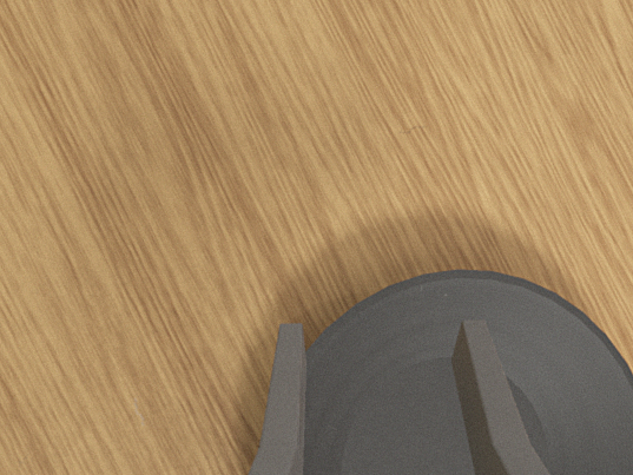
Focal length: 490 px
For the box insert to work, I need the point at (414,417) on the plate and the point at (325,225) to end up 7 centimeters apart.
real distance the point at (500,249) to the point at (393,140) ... 6 centimeters
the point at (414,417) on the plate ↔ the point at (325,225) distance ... 8 centimeters
